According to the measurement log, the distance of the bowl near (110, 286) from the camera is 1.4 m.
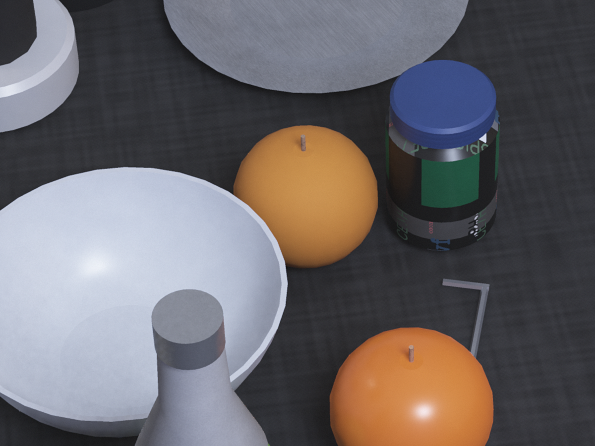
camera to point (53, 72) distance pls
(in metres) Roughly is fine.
Roughly 1.5 m.
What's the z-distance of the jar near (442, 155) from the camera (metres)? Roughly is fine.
Roughly 1.4 m.
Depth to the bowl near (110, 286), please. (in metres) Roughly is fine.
1.4 m.
